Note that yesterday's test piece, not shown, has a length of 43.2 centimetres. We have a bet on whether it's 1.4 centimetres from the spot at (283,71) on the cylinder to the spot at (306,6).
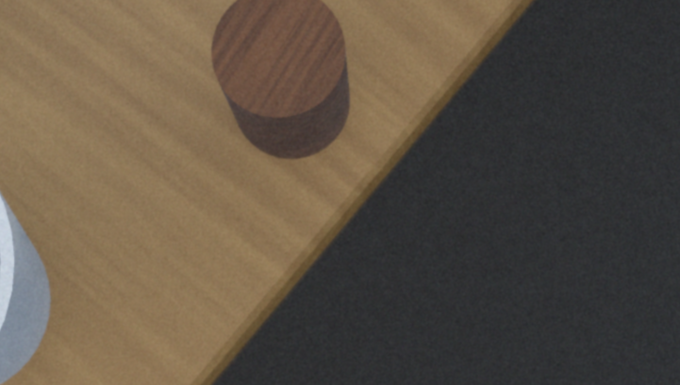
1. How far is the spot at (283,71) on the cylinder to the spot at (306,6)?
about 1.7 centimetres
